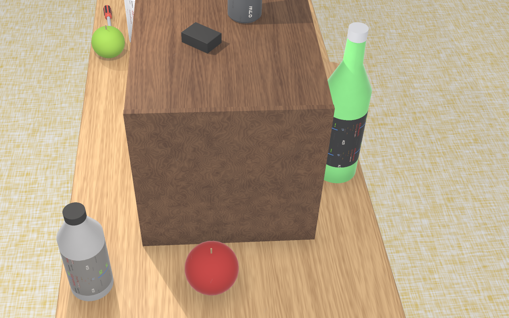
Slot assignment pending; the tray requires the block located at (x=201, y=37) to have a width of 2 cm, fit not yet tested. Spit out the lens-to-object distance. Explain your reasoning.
Physical span ≈ 3.7 cm
Opposite edges: (196, 48), (206, 26)
Span in pixels = sqrt((206 - 196)^2 + (48 - 26)^2) = 24 px
Focal length ≈ 650 px
Distance from the camera = focal length * physical span / span in pixels = 650 * 3.7 / 24 = 100.2 cm
